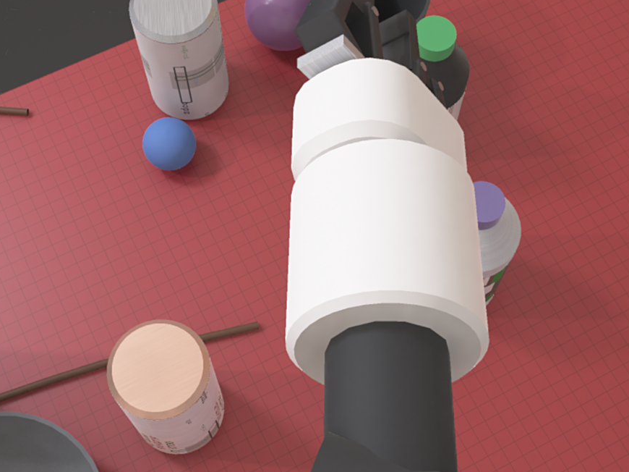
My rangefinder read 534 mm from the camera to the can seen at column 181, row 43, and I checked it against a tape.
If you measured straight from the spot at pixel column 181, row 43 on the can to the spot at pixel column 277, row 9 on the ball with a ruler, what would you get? around 81 mm
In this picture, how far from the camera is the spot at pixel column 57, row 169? around 598 mm
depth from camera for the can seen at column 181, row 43 534 mm
